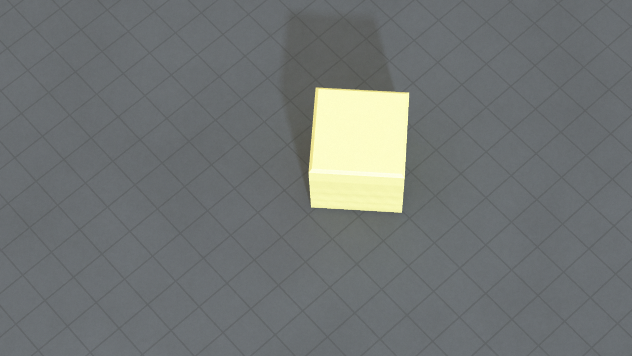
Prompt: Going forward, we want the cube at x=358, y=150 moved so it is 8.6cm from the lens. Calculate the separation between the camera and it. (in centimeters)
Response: 40.7cm

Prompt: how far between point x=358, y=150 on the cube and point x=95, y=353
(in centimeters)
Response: 9.6cm

